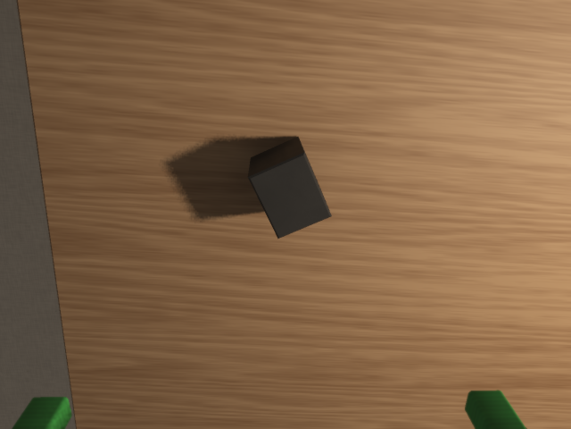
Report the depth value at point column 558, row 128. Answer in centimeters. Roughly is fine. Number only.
34
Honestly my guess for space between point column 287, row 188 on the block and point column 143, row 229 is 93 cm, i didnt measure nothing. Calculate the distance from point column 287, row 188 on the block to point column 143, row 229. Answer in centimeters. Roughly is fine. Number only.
14
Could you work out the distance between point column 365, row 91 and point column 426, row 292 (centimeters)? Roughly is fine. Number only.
19
